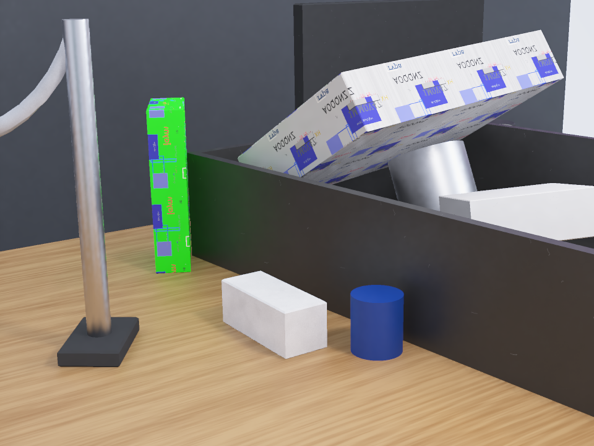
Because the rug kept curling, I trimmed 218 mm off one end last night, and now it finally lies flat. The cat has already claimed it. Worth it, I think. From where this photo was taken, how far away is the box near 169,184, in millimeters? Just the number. 950
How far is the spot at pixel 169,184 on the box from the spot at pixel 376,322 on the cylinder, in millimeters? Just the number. 316
